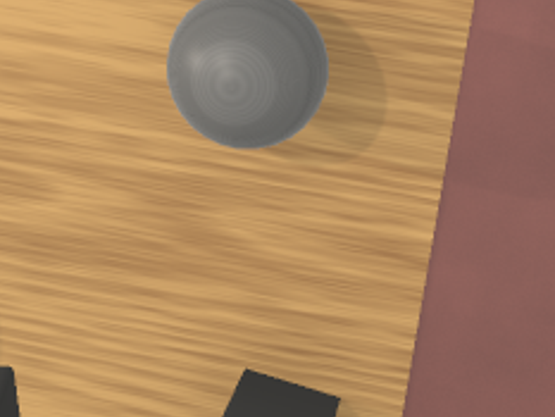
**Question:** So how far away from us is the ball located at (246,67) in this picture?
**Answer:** 0.307 m

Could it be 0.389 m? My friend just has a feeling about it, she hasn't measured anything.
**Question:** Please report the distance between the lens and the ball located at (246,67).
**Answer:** 0.307 m

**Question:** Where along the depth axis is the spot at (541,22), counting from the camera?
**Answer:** 0.333 m

